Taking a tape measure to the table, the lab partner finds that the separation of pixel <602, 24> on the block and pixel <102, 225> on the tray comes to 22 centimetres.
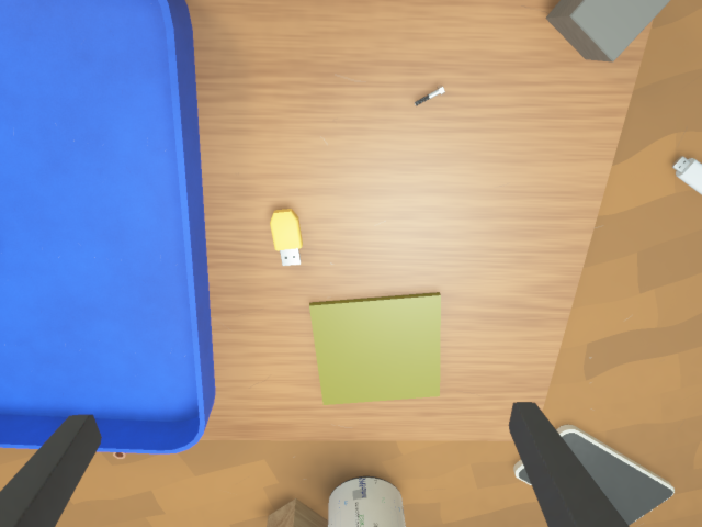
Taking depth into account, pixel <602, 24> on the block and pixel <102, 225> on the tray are 22 centimetres apart.
